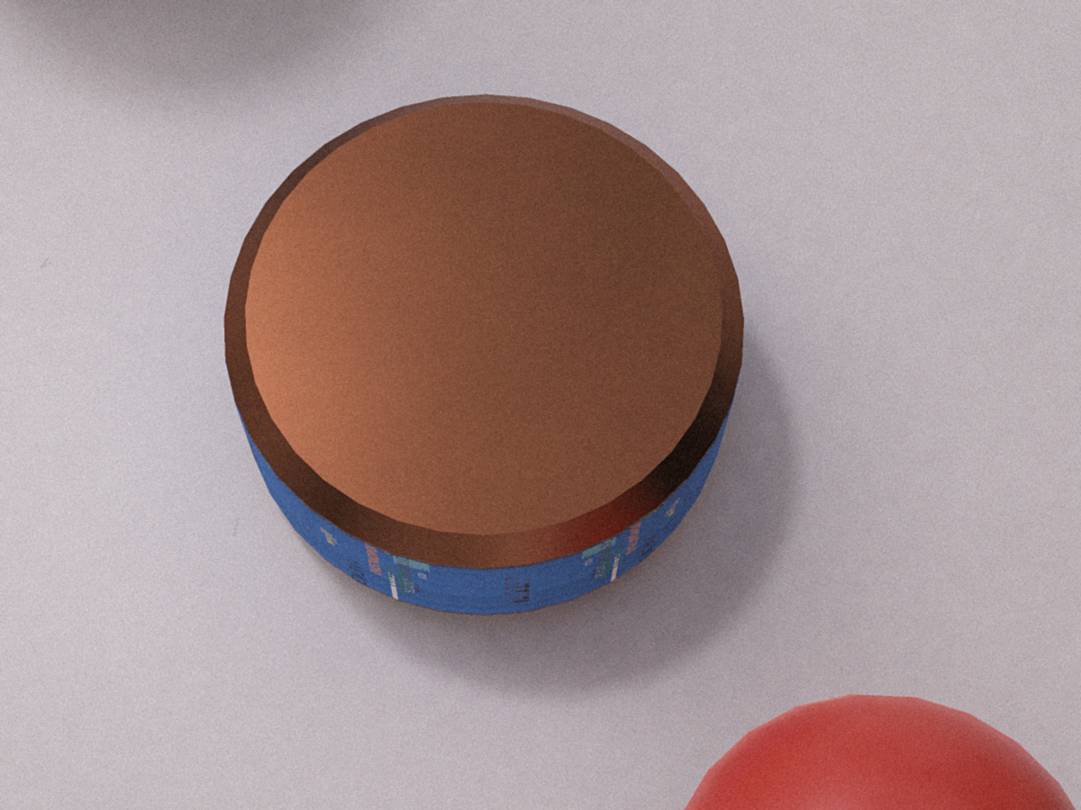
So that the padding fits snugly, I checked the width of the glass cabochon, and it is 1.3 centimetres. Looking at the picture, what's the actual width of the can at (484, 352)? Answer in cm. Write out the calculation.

Depth ≈ 30.7 cm
Edges: (228, 290), (728, 415)
Apparent size = sqrt((728 - 228)^2 + (415 - 290)^2) = 515 px
Focal length ≈ 1900 px
True size = depth * apparent size / focal length = 30.7 * 515 / 1900 = 8.3 cm
